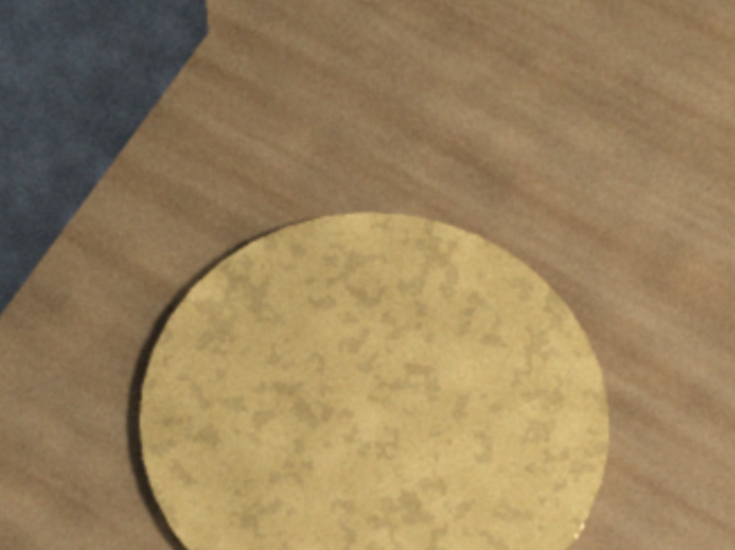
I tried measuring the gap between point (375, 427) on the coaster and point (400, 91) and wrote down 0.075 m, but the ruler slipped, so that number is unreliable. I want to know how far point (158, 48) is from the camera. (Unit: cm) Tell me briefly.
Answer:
Depth: 48.4 centimeters.
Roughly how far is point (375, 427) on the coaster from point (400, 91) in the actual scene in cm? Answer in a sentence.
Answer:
I get 8.7 centimeters.
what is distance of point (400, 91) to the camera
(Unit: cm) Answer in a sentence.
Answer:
The depth is 50.2 centimeters.
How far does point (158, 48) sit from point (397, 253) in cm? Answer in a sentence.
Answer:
It comes to 7 centimeters.
